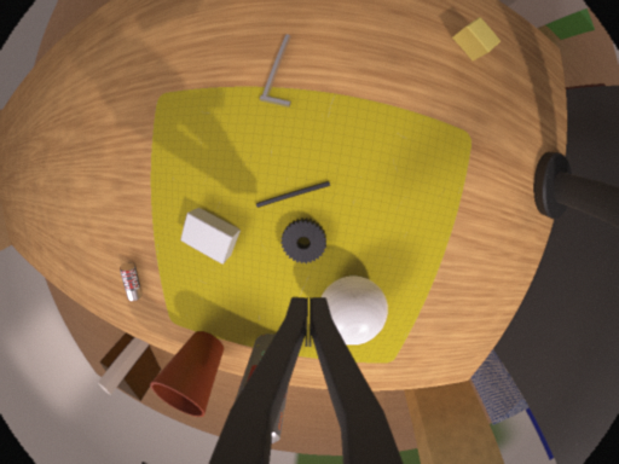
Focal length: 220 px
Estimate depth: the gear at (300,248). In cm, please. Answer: 20.8 centimetres
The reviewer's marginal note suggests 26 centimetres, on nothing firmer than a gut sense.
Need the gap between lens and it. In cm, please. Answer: 20.8 centimetres
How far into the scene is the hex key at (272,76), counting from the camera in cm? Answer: 16.4 centimetres
